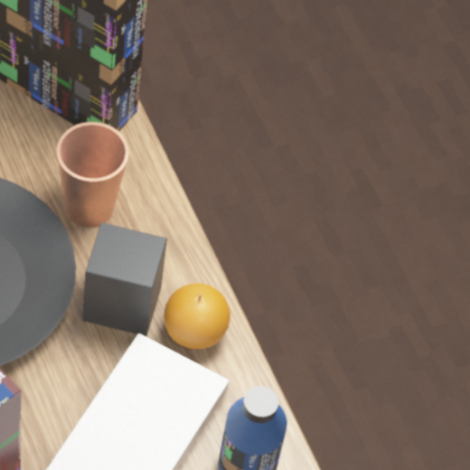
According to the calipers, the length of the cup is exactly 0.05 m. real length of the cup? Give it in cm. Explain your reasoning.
Physical span ~ 5.0 cm, as given
There's nothing to calculate: the length is 5.0 cm.
